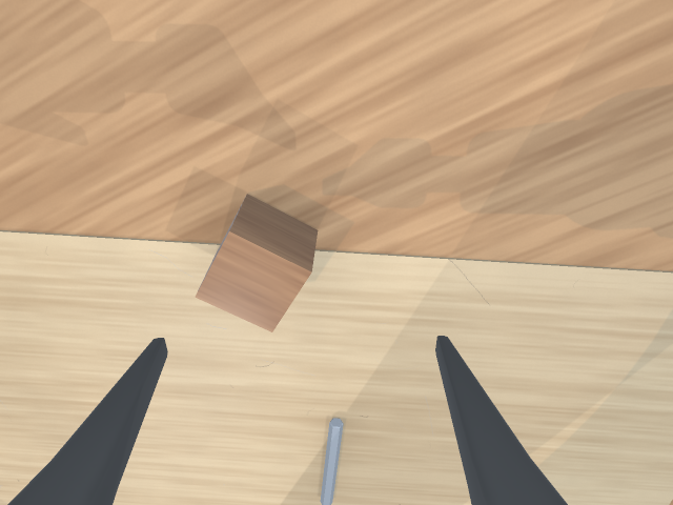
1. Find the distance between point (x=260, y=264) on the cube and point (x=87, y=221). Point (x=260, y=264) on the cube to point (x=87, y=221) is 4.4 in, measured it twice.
It's 4.4 in, as stated.
